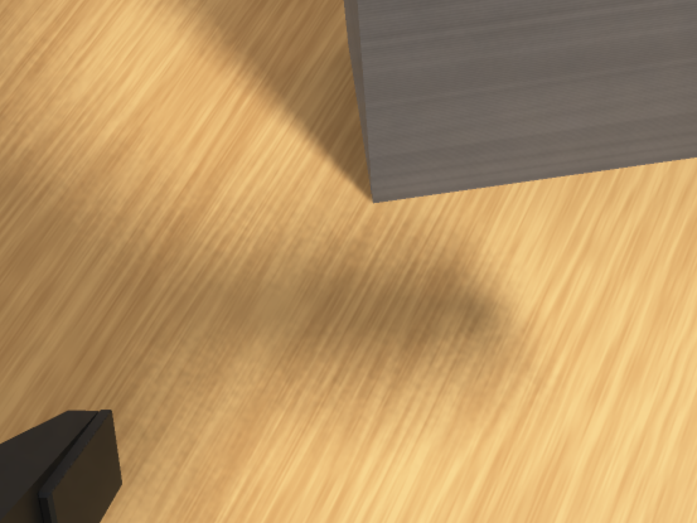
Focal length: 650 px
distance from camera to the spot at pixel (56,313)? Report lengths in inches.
5.9 inches.
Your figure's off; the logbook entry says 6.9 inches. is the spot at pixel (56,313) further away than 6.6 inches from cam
Yes.
